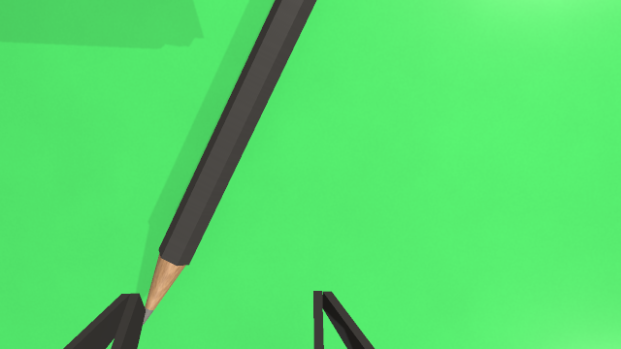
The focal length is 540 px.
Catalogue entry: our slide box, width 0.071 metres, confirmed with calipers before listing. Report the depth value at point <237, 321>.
0.164 metres
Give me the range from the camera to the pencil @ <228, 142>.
0.146 metres
